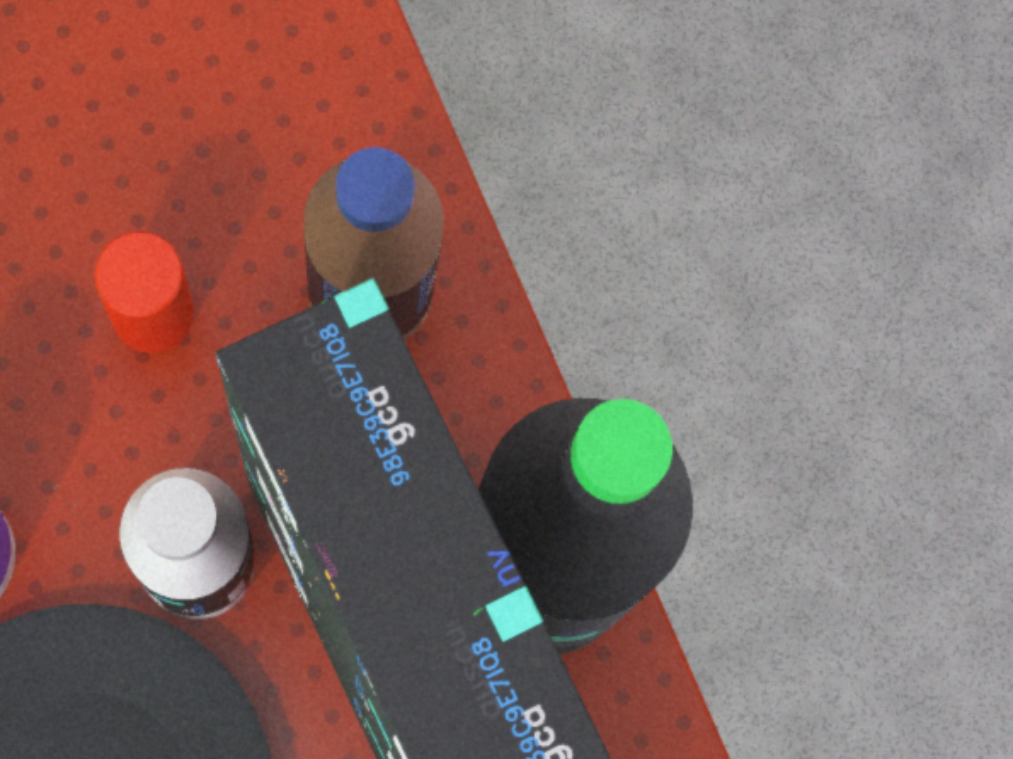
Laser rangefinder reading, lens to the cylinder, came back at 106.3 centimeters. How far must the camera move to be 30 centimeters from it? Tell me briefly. Going by the figure you gave, it's 76.3 centimeters.
